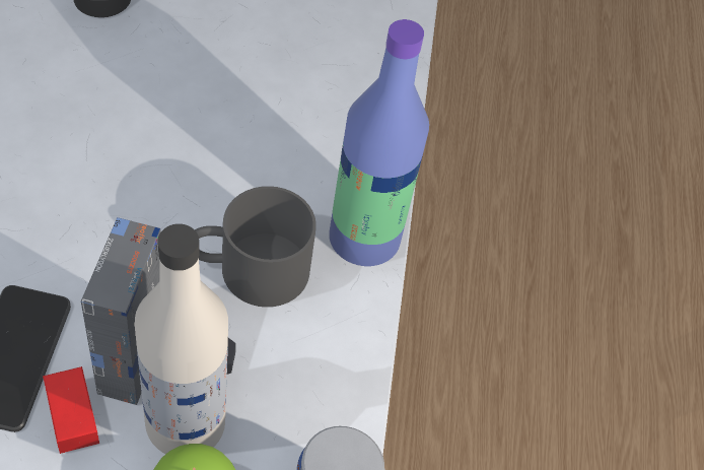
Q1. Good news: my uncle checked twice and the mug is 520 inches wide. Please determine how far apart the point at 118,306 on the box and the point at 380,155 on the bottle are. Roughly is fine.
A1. I get 11 inches.

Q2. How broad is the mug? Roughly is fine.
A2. I think there's been a mix-up: it looks like 4 inches, not 520 inches.

